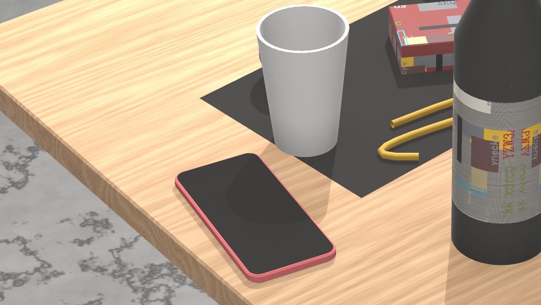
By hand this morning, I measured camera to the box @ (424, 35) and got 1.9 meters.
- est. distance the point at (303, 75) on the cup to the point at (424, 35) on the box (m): 0.2
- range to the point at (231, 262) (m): 1.7
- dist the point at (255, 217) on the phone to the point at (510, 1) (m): 0.3
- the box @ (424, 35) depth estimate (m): 1.9
